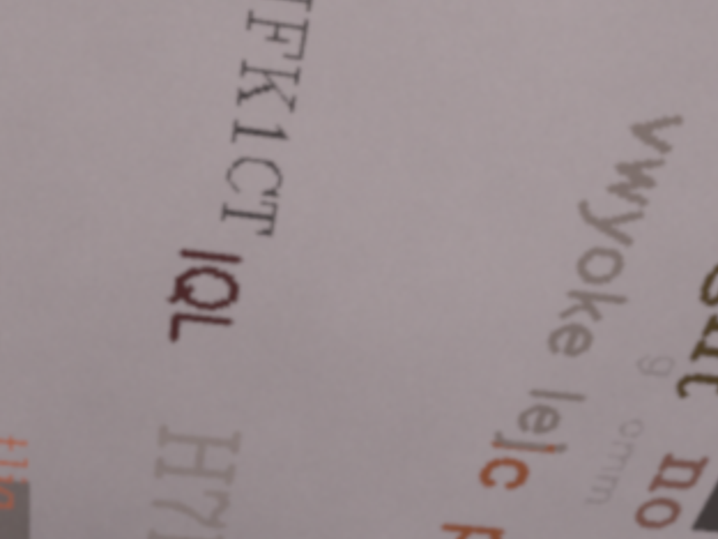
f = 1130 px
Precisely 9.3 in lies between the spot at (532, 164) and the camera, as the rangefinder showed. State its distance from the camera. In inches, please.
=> 9.3
